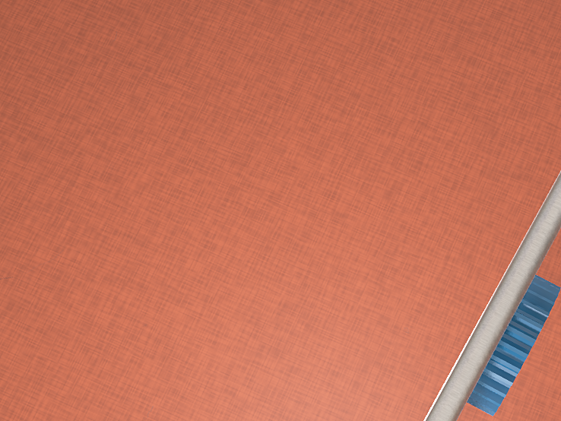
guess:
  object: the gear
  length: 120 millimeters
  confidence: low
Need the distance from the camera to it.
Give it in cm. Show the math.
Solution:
True size: about 4.8 cm
Opposite edges: (481, 409), (549, 282)
Apparent size = sqrt((549 - 481)^2 + (409 - 282)^2) = 144 px
Focal length: about 1160 px
Distance = focal length * true size / apparent size = 1160 * 4.8 / 144 = 38.7 cm
